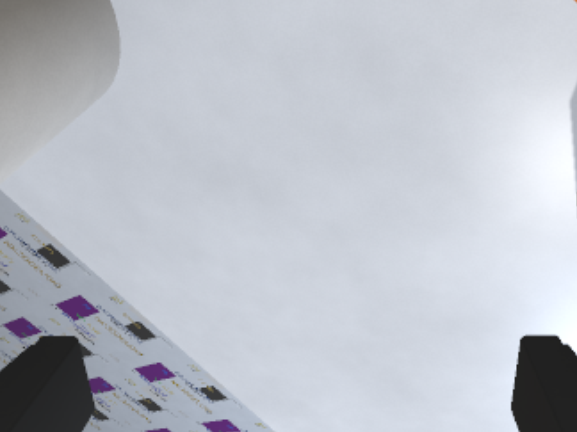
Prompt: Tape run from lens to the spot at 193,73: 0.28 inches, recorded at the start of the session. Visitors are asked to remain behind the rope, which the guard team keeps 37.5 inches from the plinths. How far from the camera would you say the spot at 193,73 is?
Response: 0.28 inches can't be right. It looks like about 8.6 inches.

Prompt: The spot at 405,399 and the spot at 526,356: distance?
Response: Around 9.7 inches.

